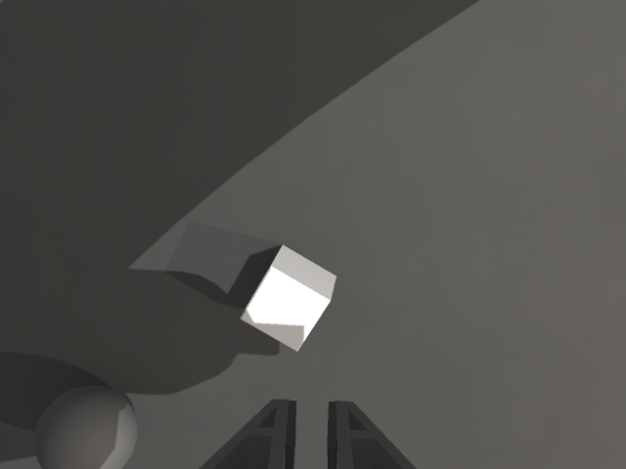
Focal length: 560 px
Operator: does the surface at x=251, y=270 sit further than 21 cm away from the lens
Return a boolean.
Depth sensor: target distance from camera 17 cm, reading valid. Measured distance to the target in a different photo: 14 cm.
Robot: false
